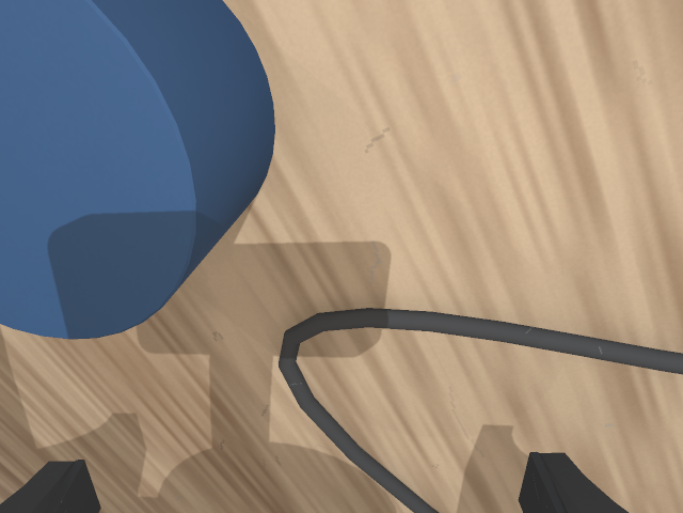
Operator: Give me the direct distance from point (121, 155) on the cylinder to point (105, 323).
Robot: 0.031 m
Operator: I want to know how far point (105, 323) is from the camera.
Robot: 0.079 m
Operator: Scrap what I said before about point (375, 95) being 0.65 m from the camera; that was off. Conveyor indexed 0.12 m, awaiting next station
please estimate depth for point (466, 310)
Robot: 0.113 m
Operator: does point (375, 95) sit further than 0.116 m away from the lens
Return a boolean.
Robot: false
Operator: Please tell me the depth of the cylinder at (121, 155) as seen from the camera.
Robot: 0.063 m
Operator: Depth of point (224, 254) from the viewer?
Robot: 0.117 m
